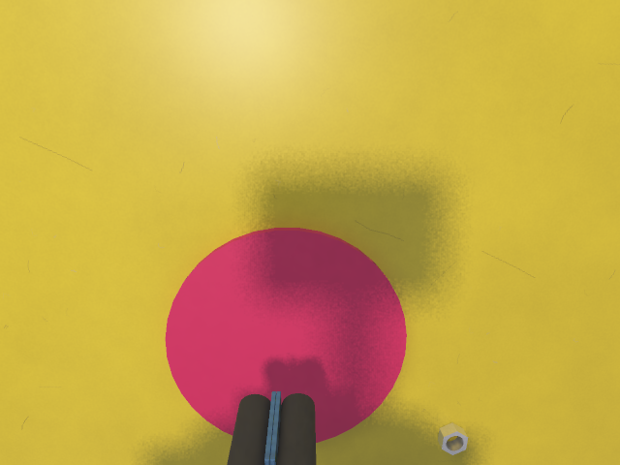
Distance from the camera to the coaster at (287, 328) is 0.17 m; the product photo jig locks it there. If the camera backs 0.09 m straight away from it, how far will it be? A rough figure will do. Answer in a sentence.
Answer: That would be 0.26 m.
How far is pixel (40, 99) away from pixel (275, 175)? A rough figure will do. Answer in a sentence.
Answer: I get 0.09 m.
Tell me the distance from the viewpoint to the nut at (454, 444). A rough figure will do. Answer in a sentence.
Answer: It's 0.19 m away.
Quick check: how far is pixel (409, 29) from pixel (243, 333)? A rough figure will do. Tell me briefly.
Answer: Straight line: 0.13 m.
